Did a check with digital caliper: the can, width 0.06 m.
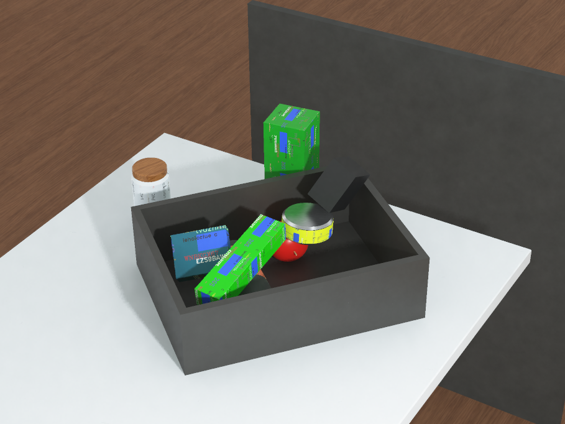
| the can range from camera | 1.5 m. |
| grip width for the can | 0.06 m. |
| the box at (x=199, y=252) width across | 0.07 m. |
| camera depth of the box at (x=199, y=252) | 1.48 m. |
